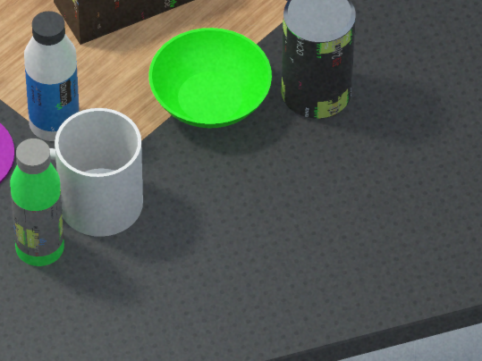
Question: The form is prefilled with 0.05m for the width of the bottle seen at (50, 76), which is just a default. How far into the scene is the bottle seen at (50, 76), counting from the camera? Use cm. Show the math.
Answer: Real size ≈ 4.7 cm
Endpoints: (26, 77), (77, 74)
Size in the image = √((77 - 26)² + (77 - 74)²) = 51 px
Focal length ≈ 3210 px
Depth = focal length × real size / size in the image = 3210 × 4.7 / 51 = 295.8 cm
